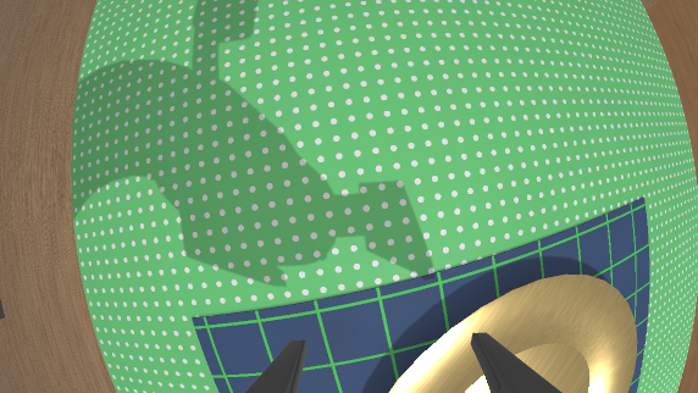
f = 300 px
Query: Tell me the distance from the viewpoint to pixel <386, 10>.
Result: 156 millimeters
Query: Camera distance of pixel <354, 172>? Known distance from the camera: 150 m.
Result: Roughly 150 millimeters. The 150 m figure must have the wrong number or unit.
